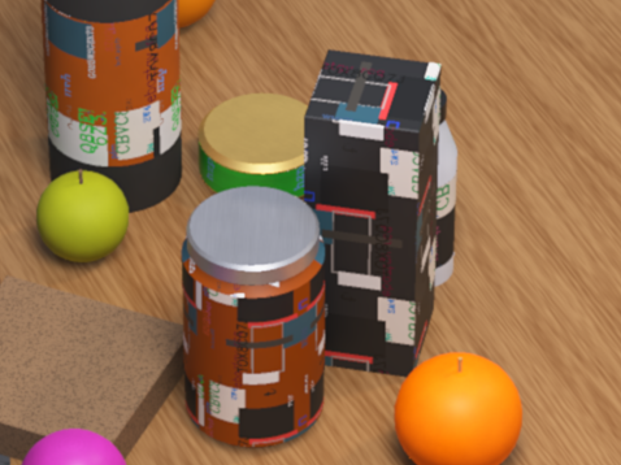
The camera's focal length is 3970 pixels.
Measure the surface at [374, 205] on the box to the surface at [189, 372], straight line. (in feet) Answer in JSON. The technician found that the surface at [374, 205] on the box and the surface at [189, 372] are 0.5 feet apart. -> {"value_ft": 0.5}
